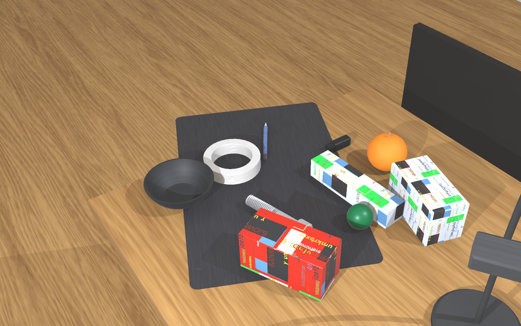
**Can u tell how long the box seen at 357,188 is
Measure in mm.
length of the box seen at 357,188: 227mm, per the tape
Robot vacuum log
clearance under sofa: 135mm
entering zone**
It's 227mm.

